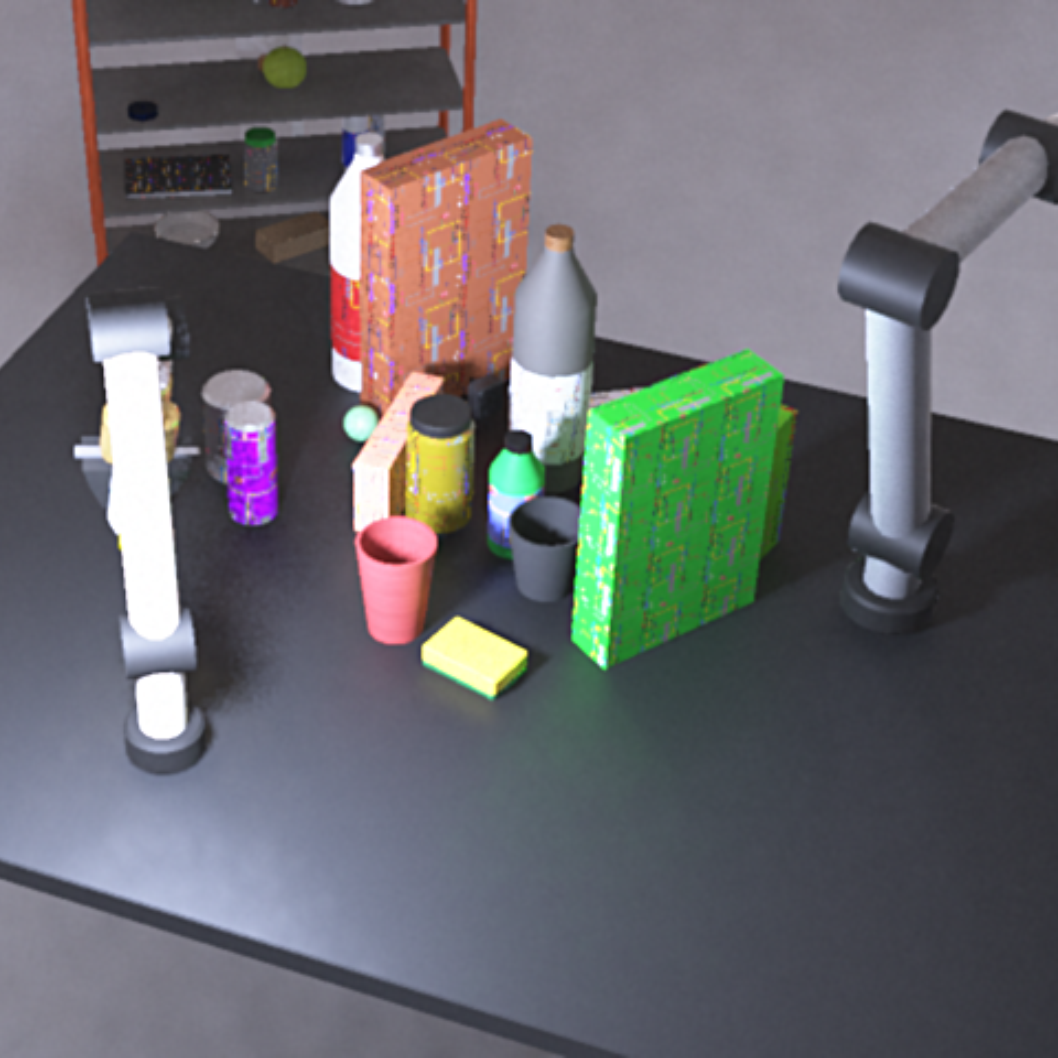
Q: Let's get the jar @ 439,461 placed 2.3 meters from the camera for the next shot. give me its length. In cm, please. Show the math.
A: Depth ~ 240.6 cm
Edge pixels: (439, 395), (439, 532)
Span in pixels = 532 - 395 = 137 px
Focal length ~ 2240 px
Actual span = depth * span in pixels / focal length = 240.6 * 137 / 2240 = 14.7 cm
